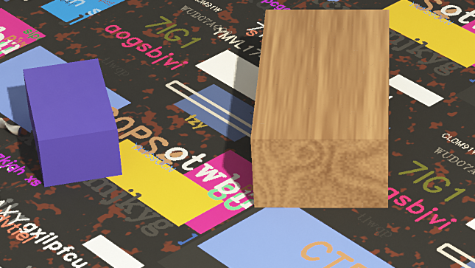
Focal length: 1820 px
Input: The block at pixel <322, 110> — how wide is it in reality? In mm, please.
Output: approximately 60 mm
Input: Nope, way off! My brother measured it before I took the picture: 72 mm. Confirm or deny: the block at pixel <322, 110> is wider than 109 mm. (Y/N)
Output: N
